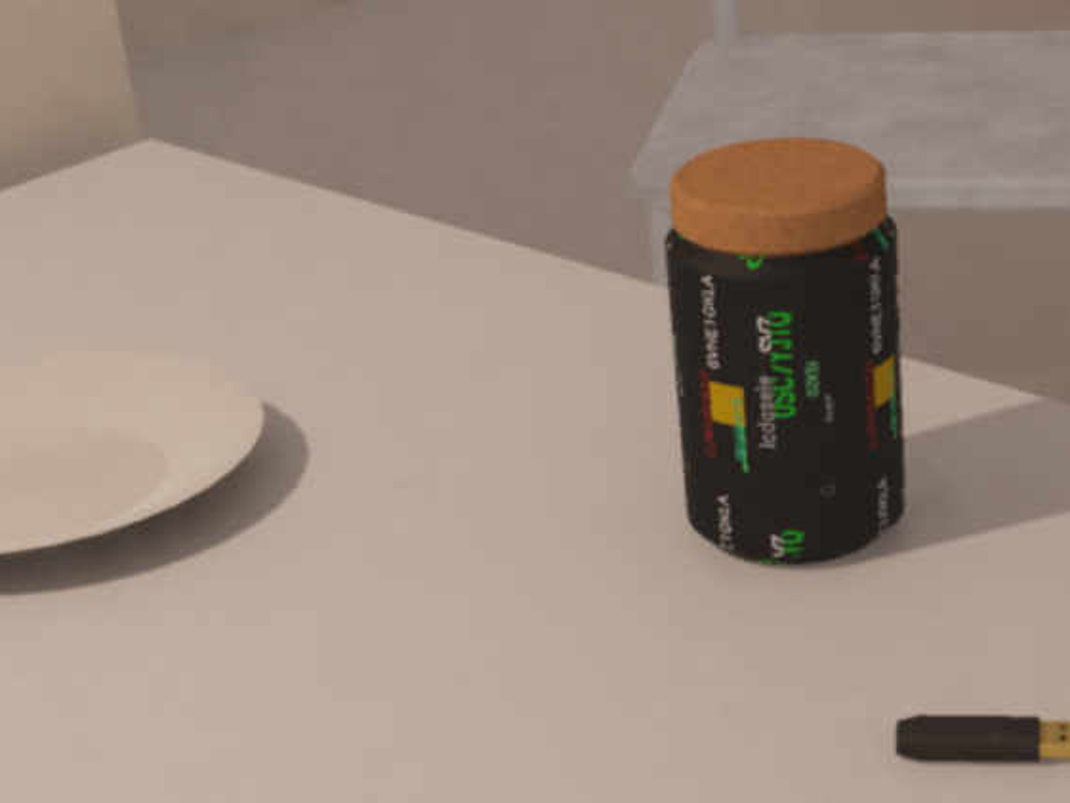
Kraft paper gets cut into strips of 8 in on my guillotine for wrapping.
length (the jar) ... 5 in.
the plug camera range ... 27 in.
